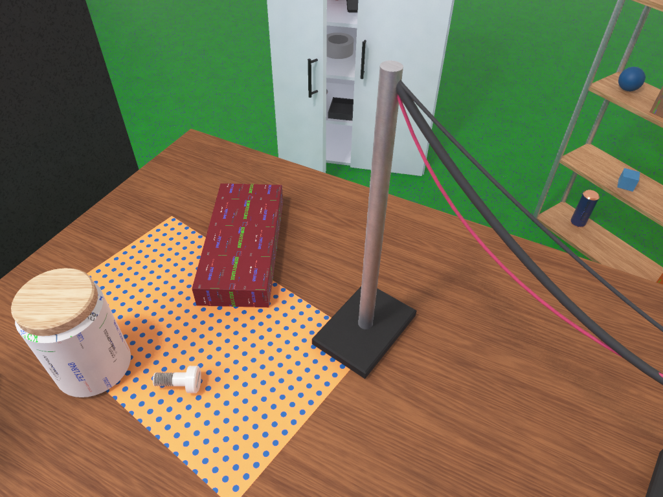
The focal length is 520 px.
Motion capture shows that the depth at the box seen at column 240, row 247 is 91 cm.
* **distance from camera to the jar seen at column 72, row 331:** 66 cm
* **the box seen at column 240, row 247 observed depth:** 91 cm
